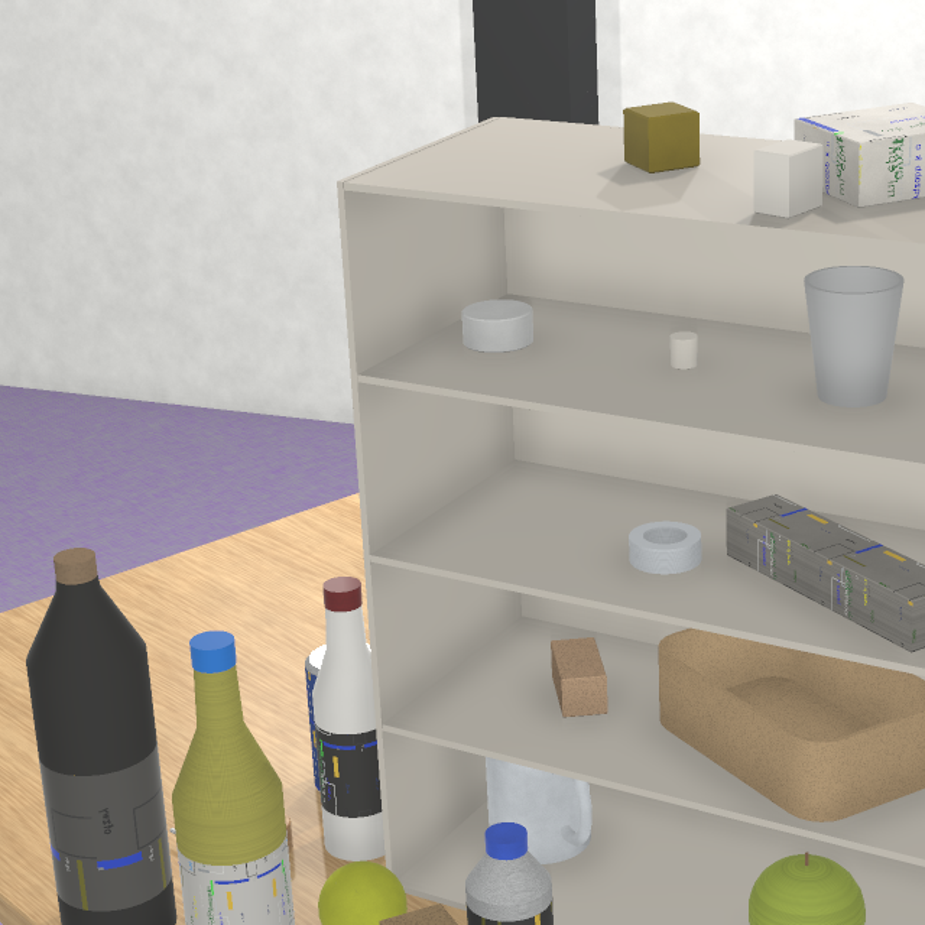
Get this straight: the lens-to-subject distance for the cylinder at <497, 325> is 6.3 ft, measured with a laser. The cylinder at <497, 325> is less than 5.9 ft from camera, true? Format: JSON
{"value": false}
